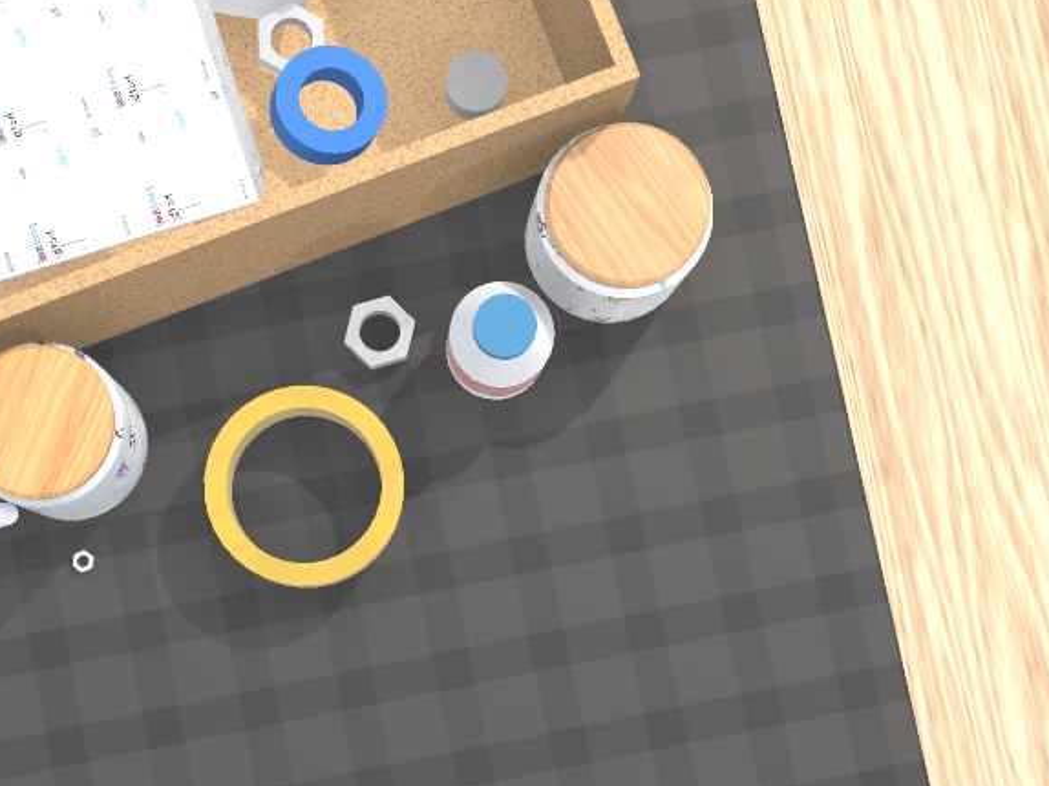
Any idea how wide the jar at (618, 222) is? 0.081 meters
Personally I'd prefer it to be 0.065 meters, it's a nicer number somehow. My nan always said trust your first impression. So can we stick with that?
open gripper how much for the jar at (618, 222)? 0.081 meters
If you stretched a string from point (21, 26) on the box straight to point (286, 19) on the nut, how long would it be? 0.179 meters
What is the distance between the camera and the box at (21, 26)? 1.148 meters
